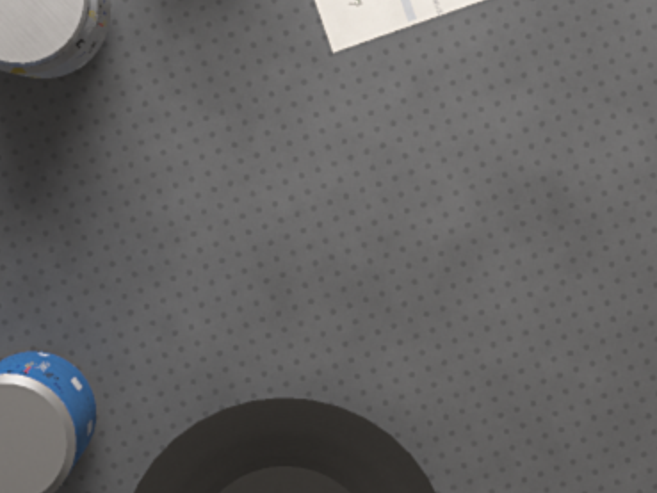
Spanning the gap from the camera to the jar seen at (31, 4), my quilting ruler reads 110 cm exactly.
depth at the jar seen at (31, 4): 110 cm
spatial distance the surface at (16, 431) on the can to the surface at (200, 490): 15 cm
